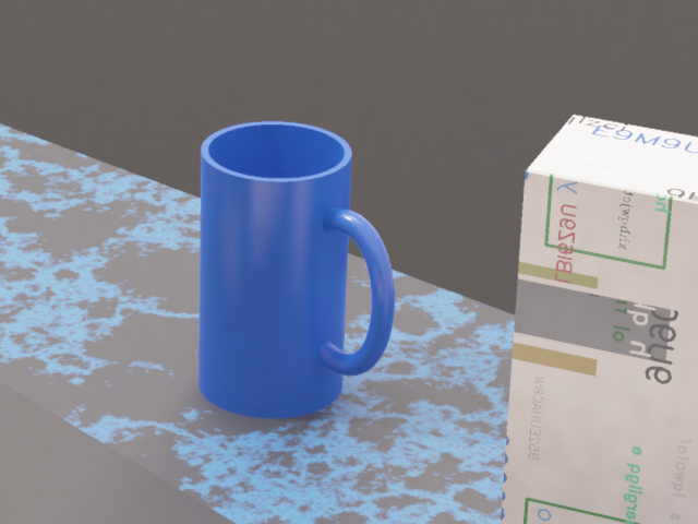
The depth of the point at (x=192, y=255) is 131.6 cm.
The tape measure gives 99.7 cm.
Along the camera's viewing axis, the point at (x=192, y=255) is 99.7 cm out.
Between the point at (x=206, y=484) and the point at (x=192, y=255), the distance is 16.8 cm.
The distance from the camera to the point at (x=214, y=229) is 86.6 cm.
